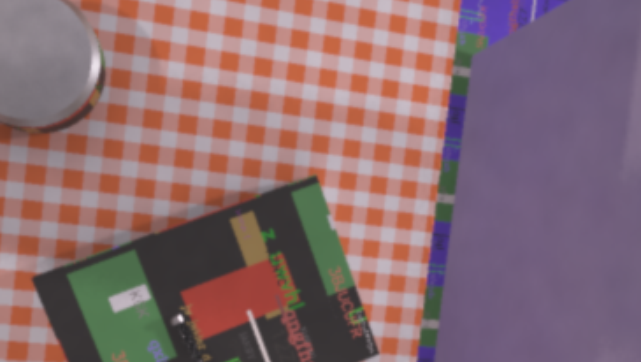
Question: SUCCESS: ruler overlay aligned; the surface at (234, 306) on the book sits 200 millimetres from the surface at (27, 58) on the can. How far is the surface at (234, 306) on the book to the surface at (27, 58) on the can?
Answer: 200 millimetres

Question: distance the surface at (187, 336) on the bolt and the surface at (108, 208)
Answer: Approximately 107 millimetres

